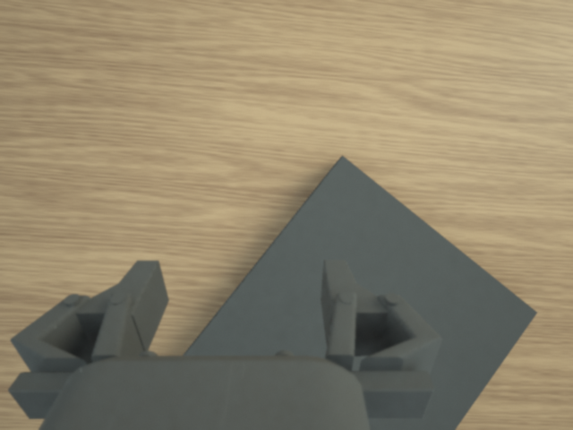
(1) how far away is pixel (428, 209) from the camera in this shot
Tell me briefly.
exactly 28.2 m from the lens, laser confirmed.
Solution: It looks closer to 28.2cm, so I'd double-check that 28.2 m.
